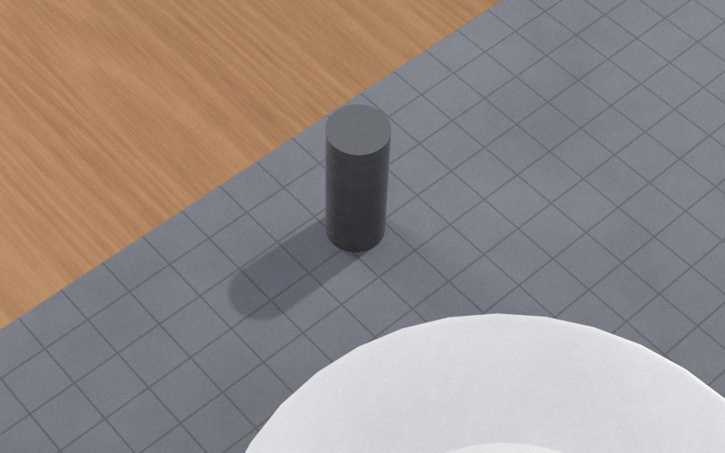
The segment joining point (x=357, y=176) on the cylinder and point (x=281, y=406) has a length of 89 millimetres.
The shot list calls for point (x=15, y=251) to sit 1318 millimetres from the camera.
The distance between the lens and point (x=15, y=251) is 1267 millimetres.
